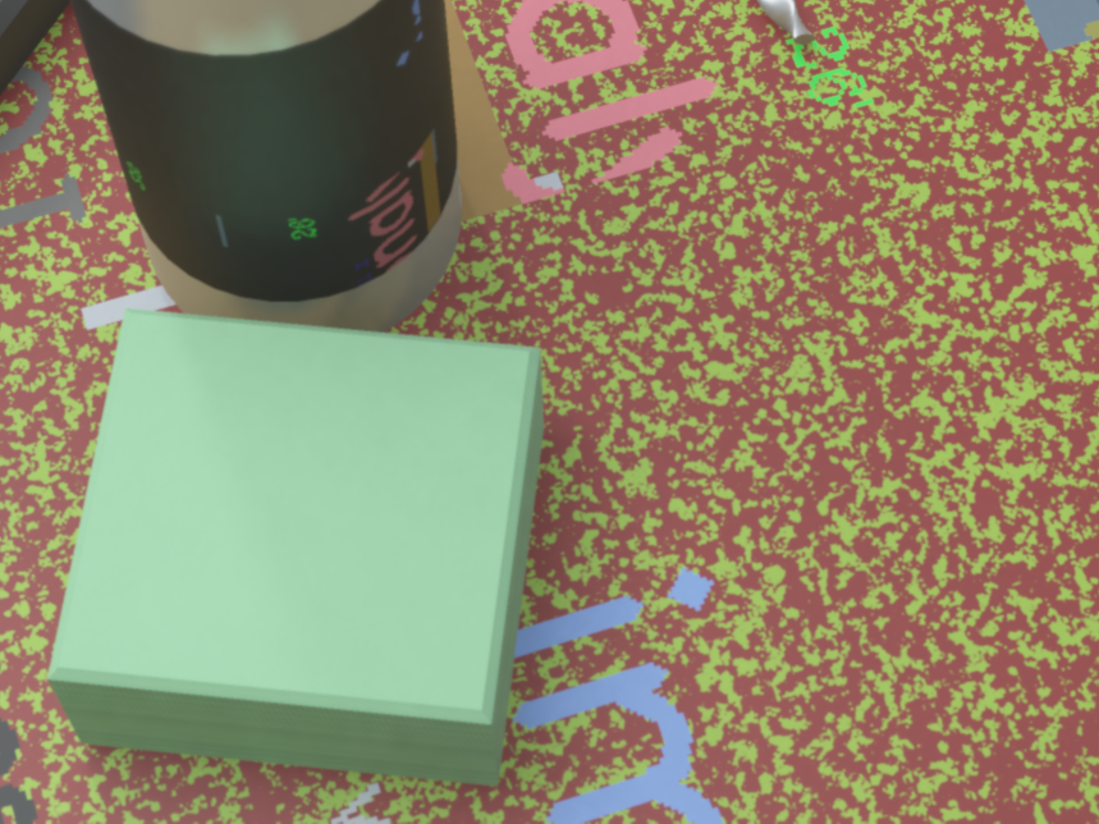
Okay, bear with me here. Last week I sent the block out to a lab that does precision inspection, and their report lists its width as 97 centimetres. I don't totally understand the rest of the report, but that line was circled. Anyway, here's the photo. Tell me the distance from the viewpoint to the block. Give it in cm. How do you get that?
97 centimetres can't be right, so I'll go by the picture.
Actual size ≈ 5.2 cm
Edges: (80, 522), (524, 567)
Size in the image = √((524 − 80)² + (567 − 522)²) = 446 px
Focal length ≈ 2720 px
Distance from the camera = focal length × actual size / size in the image = 2720 × 5.2 / 446 = 31.7 cm
